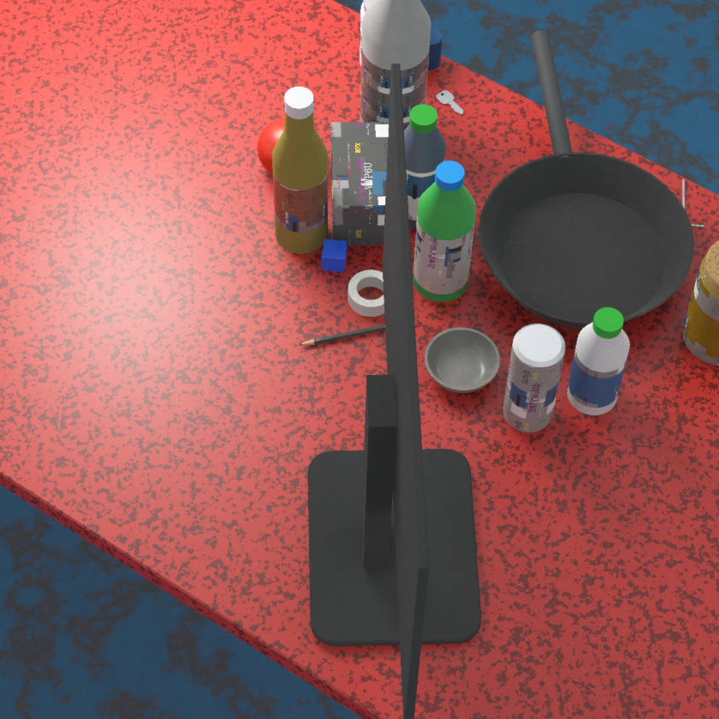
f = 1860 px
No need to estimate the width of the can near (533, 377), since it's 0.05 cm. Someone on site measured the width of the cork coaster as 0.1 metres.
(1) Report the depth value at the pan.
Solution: roughly 2.13 metres
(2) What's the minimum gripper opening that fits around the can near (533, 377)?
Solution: It looks closer to 0.05 metres, so I'd double-check that 0.05 cm.
